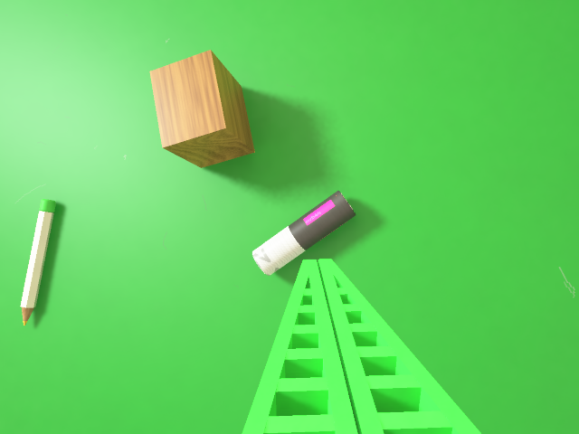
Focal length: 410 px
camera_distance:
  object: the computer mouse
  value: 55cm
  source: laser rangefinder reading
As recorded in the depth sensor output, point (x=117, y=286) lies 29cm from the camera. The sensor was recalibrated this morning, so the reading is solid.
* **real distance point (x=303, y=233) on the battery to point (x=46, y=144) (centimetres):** 22
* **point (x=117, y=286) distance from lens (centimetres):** 29
